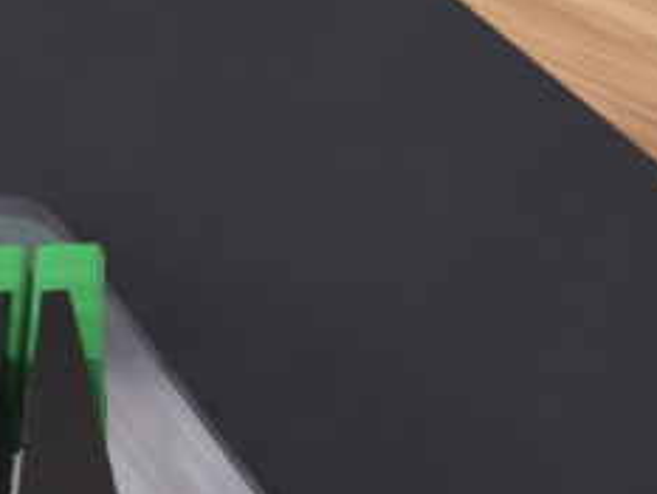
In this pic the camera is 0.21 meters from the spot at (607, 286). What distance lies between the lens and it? 0.21 meters.
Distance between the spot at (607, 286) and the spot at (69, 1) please 0.096 meters.
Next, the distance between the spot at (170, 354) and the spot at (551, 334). 0.06 meters.
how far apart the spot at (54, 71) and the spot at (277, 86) 0.034 meters.
